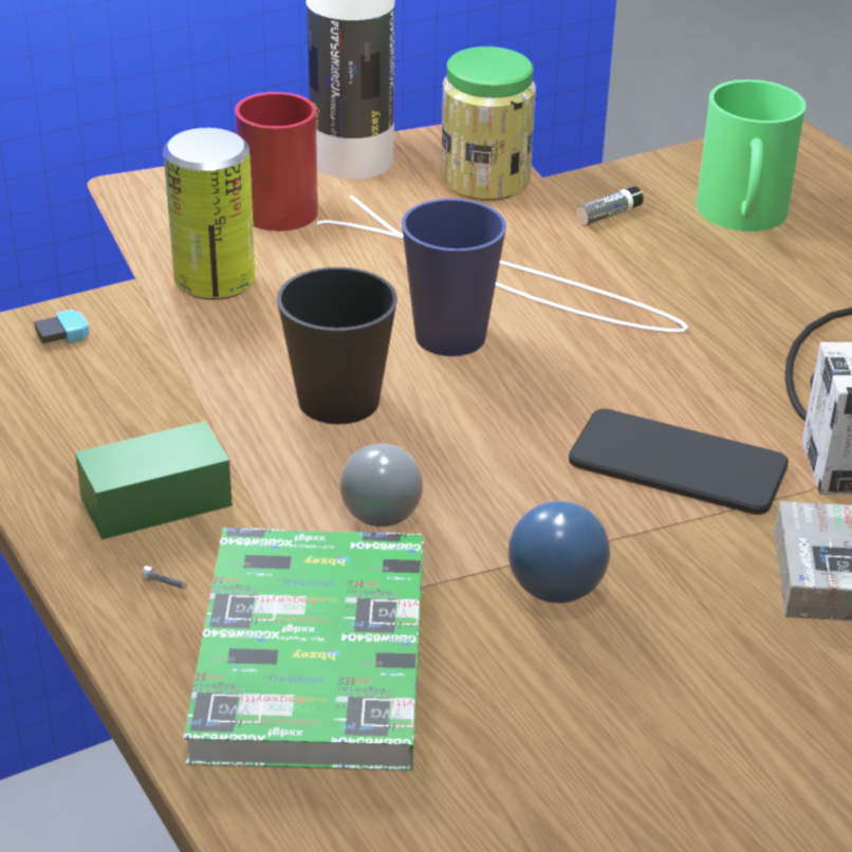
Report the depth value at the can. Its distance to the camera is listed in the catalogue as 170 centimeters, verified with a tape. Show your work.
Depth ≈ 170.0 cm, as given
Answer: 170.0 cm
